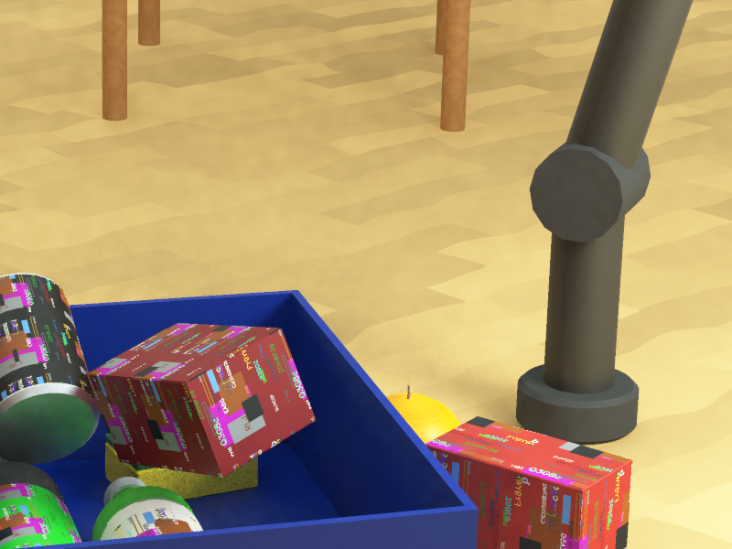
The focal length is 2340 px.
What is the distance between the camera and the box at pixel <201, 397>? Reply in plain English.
I'd estimate 1.4 meters.
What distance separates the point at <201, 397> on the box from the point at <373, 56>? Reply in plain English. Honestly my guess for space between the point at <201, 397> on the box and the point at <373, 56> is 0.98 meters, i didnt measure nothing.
Close to 1.61 meters.
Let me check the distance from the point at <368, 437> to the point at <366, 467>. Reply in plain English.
Around 0.02 meters, point to point.
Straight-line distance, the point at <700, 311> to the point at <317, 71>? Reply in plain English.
Straight line: 0.93 meters.
